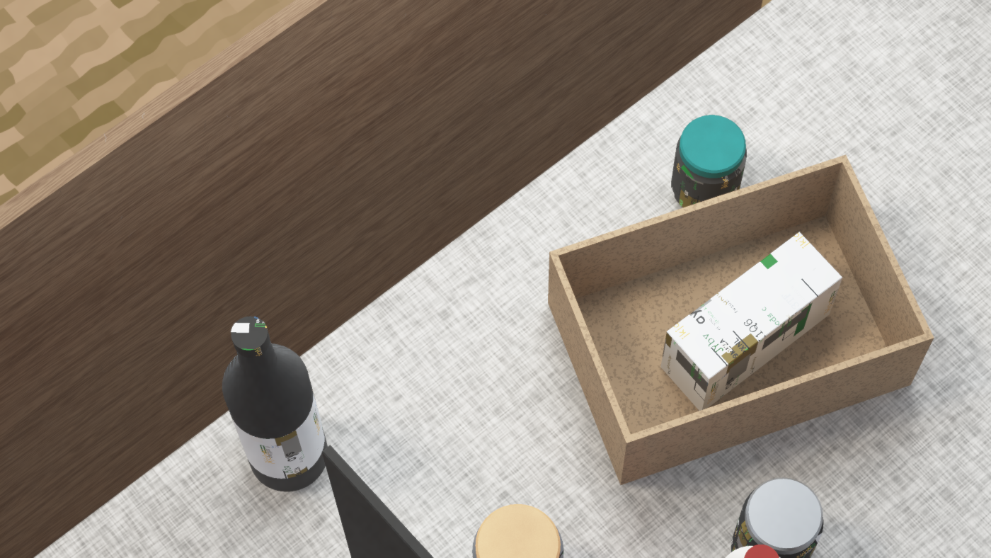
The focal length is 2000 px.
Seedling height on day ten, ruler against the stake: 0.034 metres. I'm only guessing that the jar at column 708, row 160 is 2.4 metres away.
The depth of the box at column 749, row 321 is 1.9 metres.
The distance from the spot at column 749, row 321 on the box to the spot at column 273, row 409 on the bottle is 0.5 metres.
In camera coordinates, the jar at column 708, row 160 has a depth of 1.9 metres.
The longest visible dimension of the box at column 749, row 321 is 0.2 metres.
